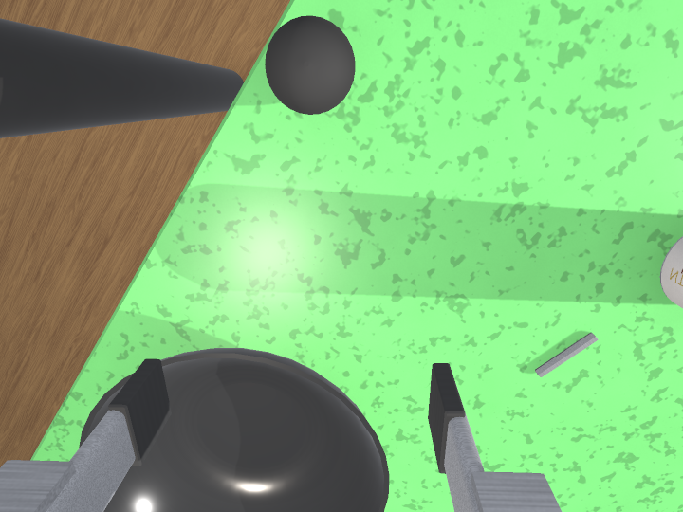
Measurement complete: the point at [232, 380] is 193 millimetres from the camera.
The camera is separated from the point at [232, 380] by 193 millimetres.
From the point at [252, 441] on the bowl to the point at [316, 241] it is 108 millimetres.
